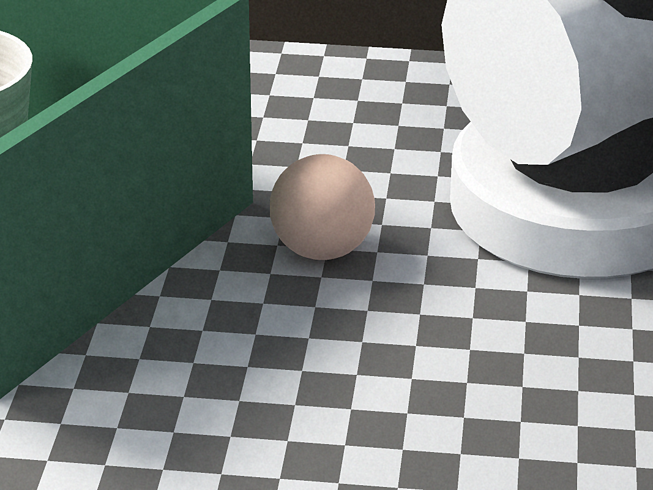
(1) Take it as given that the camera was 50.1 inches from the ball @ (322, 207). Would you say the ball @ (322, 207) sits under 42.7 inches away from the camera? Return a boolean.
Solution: false
